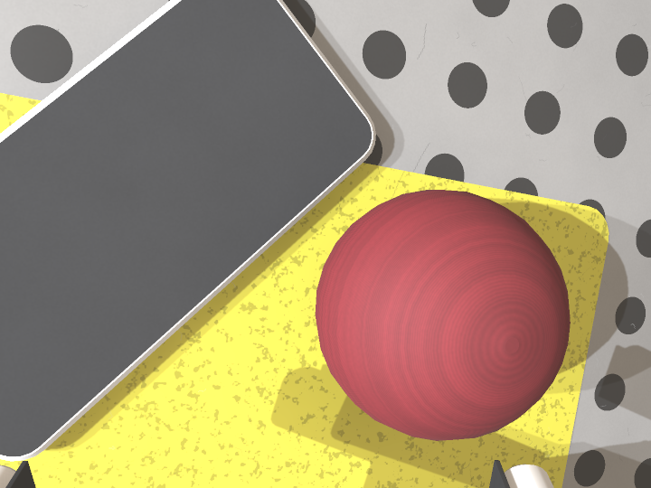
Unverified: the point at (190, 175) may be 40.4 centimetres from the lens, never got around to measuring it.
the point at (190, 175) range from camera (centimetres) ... 15
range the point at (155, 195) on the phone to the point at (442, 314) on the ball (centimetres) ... 8.4
